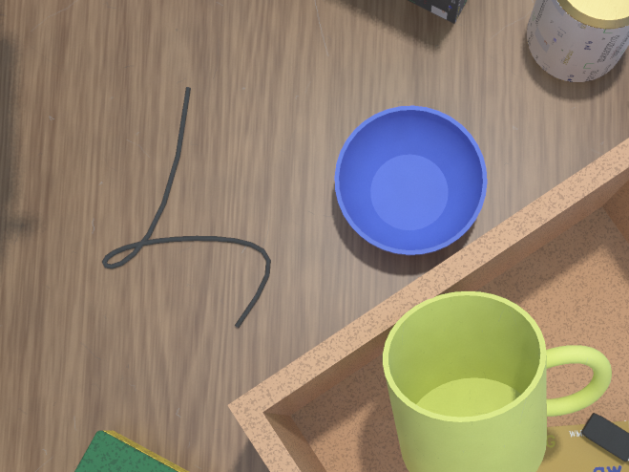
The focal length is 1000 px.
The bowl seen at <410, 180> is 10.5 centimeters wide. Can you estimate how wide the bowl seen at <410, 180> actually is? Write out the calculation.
Physical size = 10.5 cm (from the question)
No estimate is needed, so the answer is 10.5 cm.
